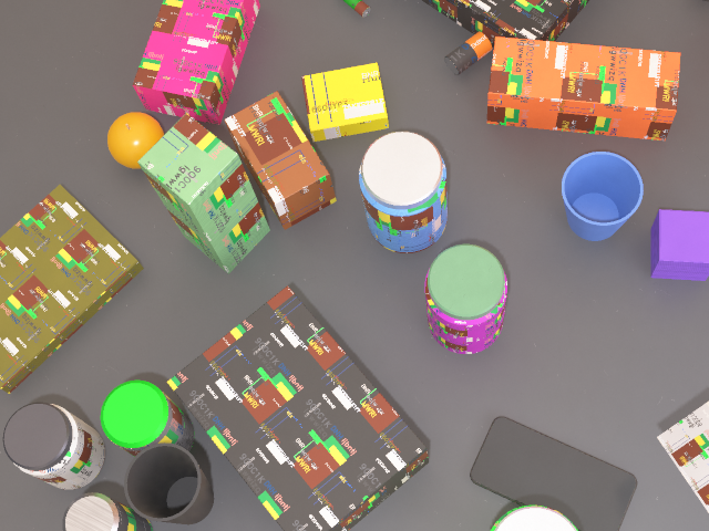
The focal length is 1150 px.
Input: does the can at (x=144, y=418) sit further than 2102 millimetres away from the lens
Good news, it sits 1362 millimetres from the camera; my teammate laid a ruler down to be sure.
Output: no
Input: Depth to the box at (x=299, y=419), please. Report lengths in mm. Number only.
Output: 1394
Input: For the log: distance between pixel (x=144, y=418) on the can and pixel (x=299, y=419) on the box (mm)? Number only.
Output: 186
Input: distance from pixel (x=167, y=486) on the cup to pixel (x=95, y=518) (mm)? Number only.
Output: 169
